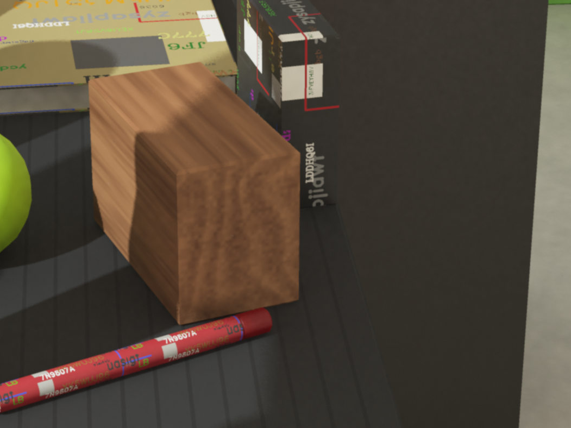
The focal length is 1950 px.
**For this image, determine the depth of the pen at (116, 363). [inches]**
29.8 inches

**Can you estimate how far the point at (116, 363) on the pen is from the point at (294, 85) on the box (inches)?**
6.9 inches

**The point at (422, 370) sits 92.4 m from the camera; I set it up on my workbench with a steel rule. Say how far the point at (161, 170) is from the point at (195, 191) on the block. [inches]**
0.7 inches

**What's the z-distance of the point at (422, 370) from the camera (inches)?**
Roughly 92.4 inches. The 92.4 m figure must have the wrong number or unit.

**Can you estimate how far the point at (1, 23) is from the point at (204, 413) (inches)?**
15.5 inches

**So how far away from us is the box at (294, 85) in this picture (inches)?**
34.2 inches

